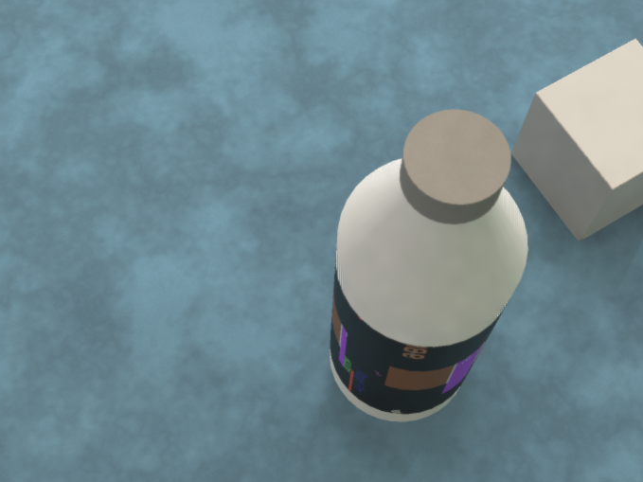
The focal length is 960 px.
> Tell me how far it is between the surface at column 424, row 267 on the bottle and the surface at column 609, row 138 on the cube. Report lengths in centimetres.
17
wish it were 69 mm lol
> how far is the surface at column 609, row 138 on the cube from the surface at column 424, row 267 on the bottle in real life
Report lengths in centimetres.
17
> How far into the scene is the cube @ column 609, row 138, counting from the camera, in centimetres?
42.5
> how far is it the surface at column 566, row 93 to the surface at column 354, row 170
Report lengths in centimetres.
10.9
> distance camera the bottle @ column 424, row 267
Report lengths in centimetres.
29.4
